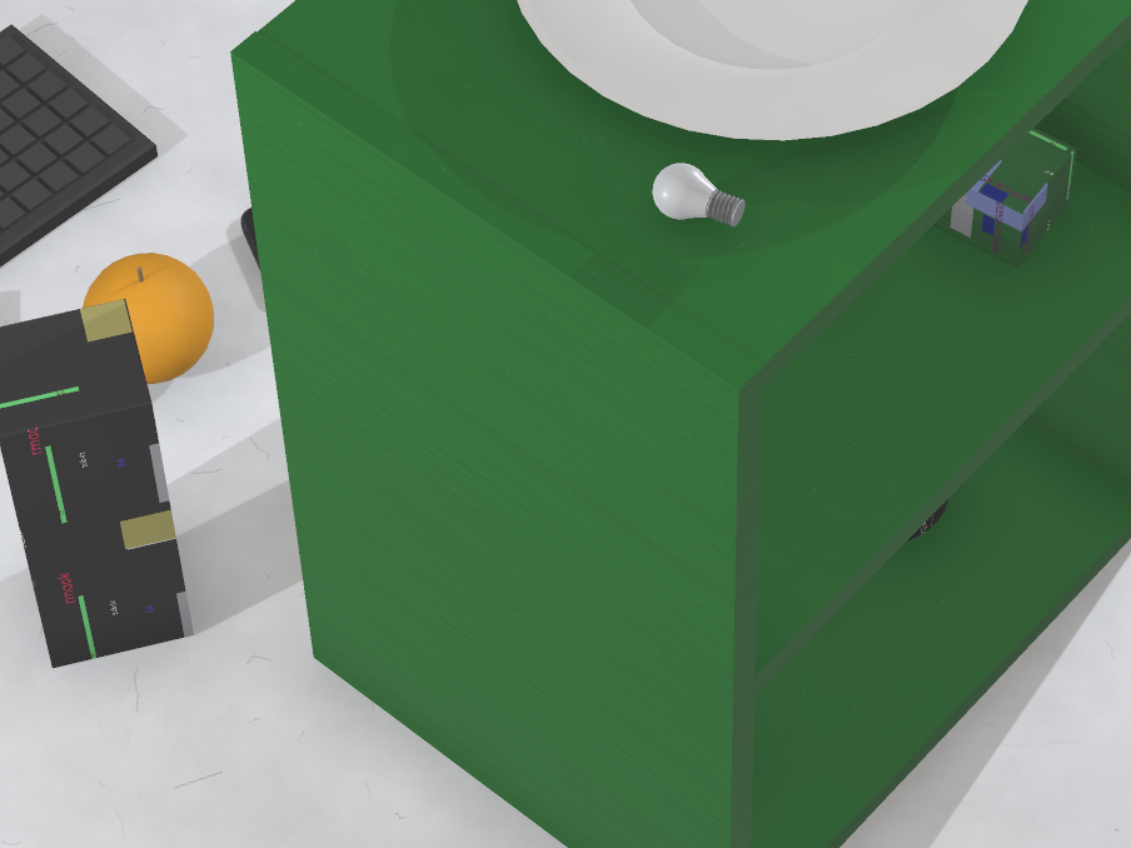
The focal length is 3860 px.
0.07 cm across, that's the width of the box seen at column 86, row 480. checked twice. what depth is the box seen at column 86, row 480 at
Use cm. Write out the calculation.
0.07 cm can't be right, so I'll go by the picture.
True size ≈ 7.3 cm
Endpoints: (13, 500), (163, 466)
Size in pixels = sqrt((163 - 13)^2 + (500 - 466)^2) = 154 px
Distance = focal length * true size / size in pixels = 3860 * 7.3 / 154 = 183.0 cm
